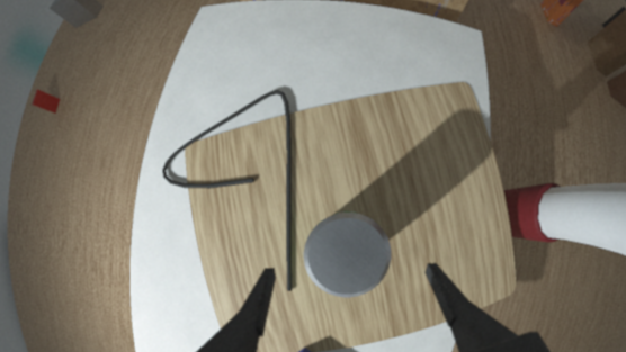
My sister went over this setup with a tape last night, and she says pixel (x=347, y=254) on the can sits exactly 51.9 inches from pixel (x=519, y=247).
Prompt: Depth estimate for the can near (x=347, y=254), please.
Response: The depth is 7.3 inches.

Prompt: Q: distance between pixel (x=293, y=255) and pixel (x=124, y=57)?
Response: I get 84.8 inches.

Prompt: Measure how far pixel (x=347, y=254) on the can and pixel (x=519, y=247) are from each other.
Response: 51.9 inches, going by the figure you gave.

